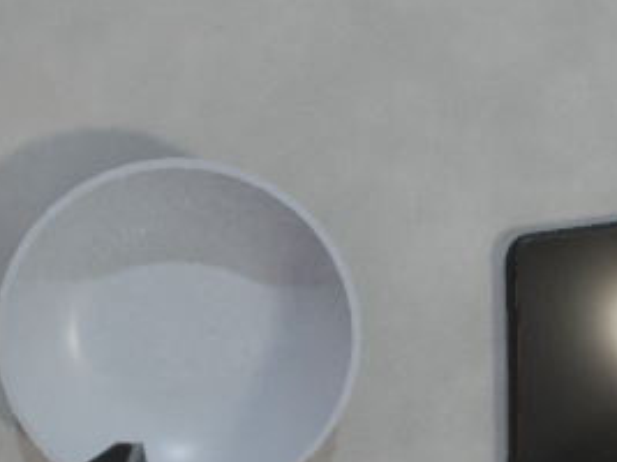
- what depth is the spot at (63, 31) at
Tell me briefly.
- About 0.23 m from the camera.
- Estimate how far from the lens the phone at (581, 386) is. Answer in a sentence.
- The phone at (581, 386) sits about 0.277 m away.
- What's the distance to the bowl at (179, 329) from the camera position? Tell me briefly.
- About 0.247 m from the camera.
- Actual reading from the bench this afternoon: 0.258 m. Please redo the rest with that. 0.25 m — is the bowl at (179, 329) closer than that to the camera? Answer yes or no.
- No.
